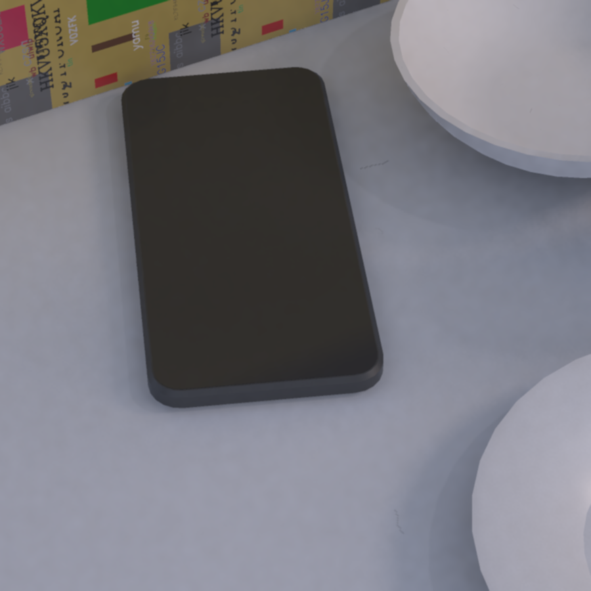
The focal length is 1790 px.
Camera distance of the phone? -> 59.8 centimetres
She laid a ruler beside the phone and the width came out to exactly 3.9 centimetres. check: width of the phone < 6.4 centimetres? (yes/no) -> Yes
